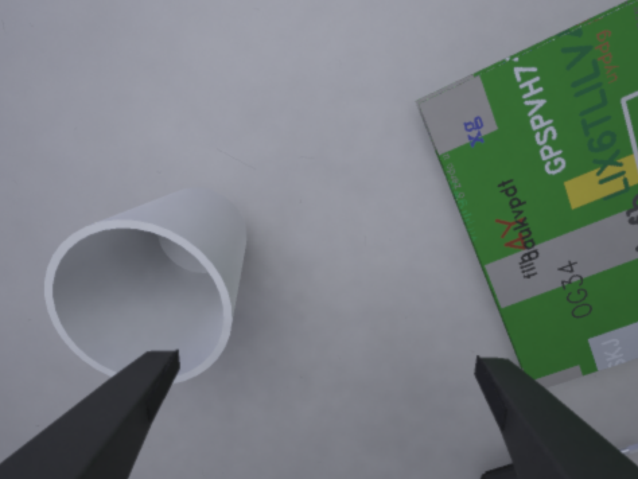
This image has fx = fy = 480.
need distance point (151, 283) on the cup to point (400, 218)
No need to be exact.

Around 13 centimetres.

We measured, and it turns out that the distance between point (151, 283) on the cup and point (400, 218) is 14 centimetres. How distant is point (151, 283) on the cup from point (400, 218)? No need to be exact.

Based on your figure, 14 centimetres.

